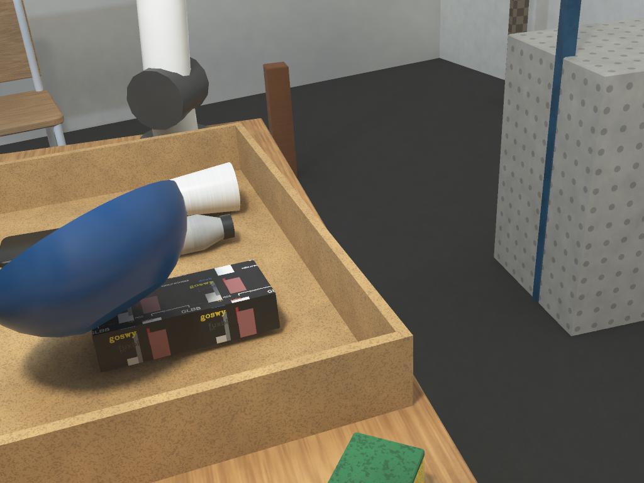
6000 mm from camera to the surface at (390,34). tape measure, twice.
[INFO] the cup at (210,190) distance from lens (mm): 1286
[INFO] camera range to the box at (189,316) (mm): 937
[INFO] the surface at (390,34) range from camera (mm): 6000
